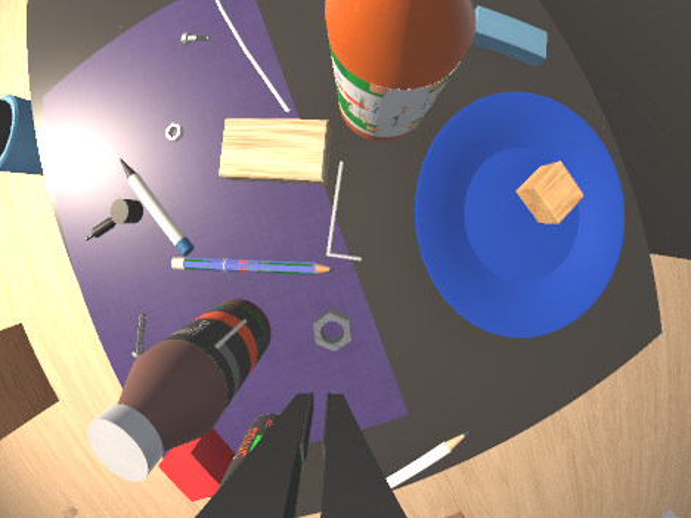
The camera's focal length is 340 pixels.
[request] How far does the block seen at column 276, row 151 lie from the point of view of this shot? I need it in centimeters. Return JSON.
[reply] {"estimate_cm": 21.2}
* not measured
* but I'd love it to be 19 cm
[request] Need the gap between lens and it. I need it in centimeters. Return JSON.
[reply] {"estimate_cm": 21.2}
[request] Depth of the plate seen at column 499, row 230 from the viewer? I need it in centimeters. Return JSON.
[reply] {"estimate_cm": 23.7}
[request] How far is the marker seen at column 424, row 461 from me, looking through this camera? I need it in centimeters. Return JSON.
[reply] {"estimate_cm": 25.5}
